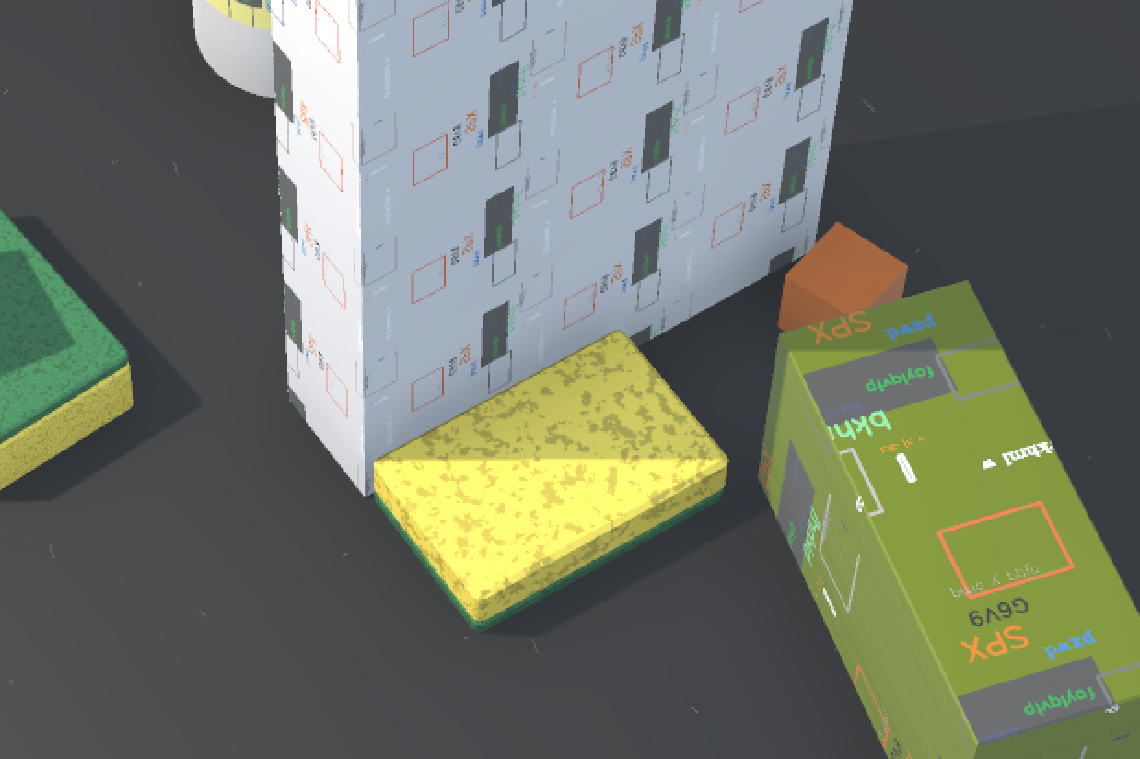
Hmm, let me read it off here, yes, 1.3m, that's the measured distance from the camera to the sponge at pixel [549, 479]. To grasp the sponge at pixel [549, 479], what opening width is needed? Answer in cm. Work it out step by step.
Distance: about 130.0 cm (your figure)
Endpoints: (502, 390), (600, 566)
Span in pixels = sqrt((600 - 502)^2 + (566 - 390)^2) = 201 px
Focal length: about 3750 px
True span = distance * span in pixels / focal length = 130.0 * 201 / 3750 = 7.0 cm
